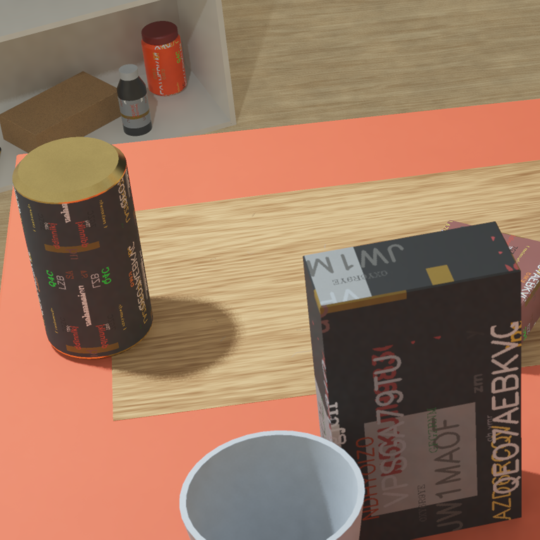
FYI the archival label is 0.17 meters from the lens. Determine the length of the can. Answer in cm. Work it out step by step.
Distance from the camera ≈ 98.1 cm
Edge pixels: (63, 139), (101, 358)
Size in pixels = √((101 − 63)² + (358 − 139)²) = 222 px
Focal length ≈ 1660 px
Real size = distance from the camera × size in pixels / focal length = 98.1 × 222 / 1660 = 13.1 cm
